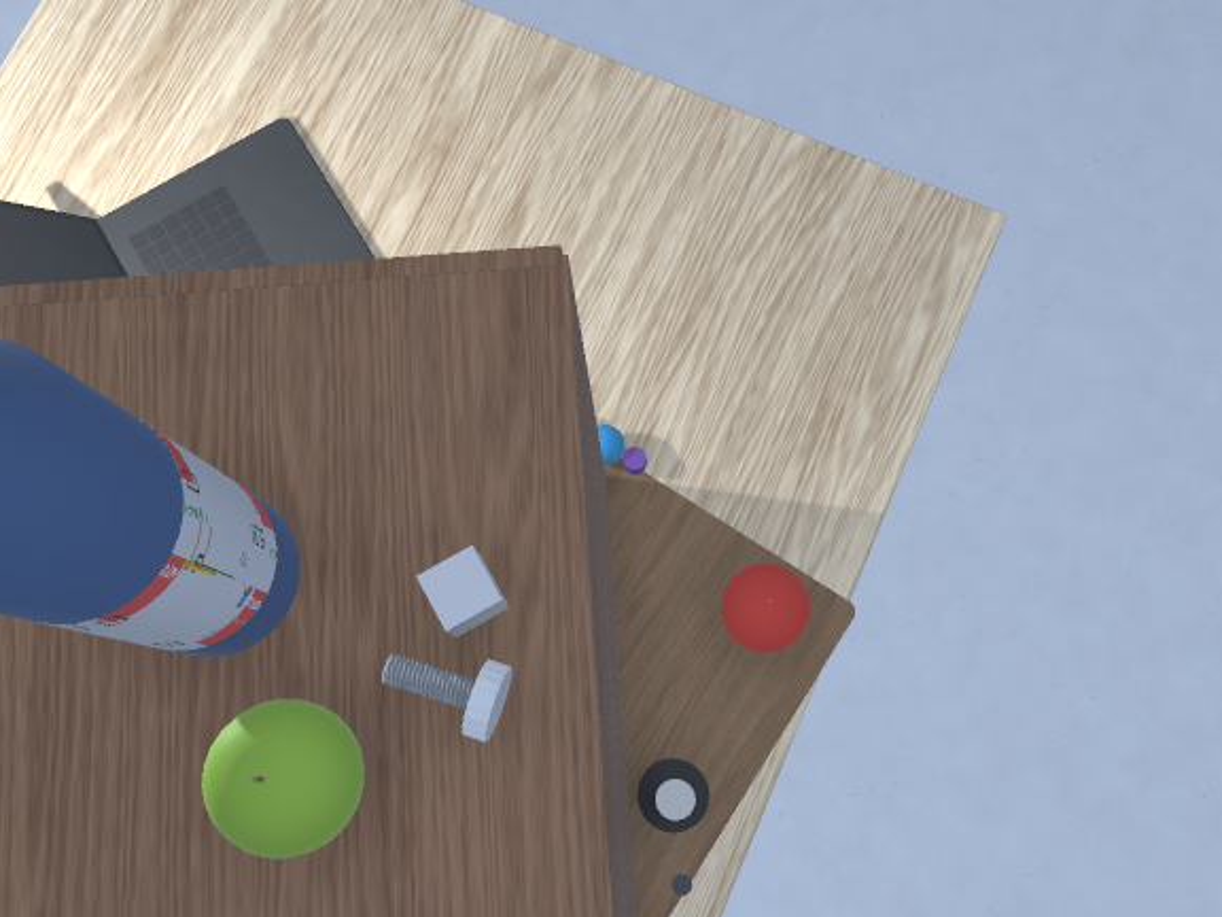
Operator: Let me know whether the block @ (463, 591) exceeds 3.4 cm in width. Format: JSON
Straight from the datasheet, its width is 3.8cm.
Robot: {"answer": true}
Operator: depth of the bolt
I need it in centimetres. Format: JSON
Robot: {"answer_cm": 68.2}
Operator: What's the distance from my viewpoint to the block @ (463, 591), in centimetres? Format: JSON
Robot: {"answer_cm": 68.6}
